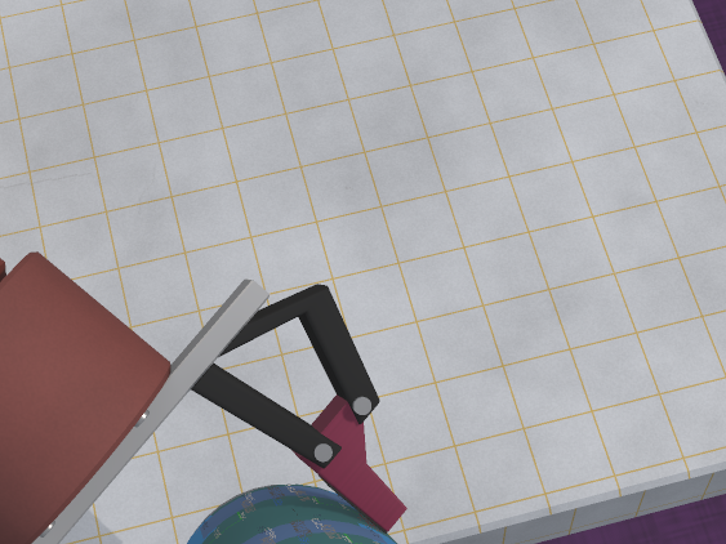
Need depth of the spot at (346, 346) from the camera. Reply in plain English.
The spot at (346, 346) is at a depth of 0.397 m.
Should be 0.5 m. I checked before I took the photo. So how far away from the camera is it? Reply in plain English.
The camera sees the spot at (346, 346) at a depth of 0.5 m.
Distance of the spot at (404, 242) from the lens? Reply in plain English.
The z-distance from the camera to the spot at (404, 242) is 0.71 m.
